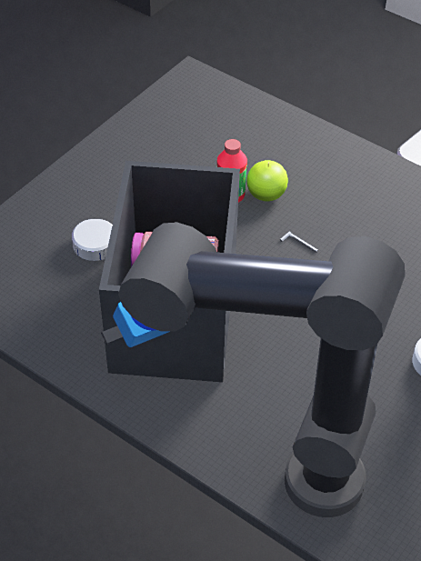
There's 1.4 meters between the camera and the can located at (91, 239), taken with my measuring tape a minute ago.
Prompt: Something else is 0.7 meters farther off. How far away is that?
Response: It works out to 2.1 meters.

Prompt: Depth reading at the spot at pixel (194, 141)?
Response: Depth: 1.58 meters.

